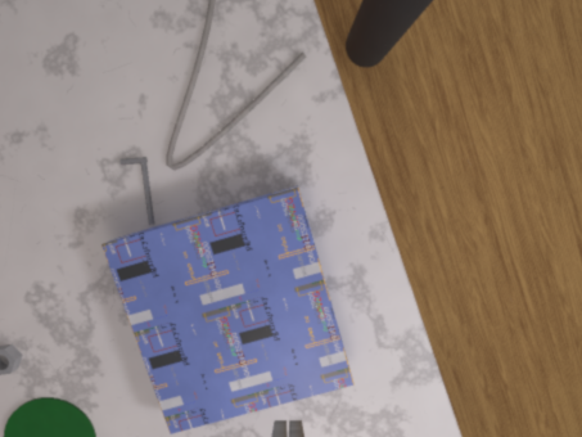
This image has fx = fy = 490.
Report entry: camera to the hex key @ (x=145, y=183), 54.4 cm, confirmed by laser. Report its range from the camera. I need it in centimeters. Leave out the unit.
54.4

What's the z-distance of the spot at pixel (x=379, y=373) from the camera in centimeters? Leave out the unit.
57.3

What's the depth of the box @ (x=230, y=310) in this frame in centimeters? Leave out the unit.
51.7

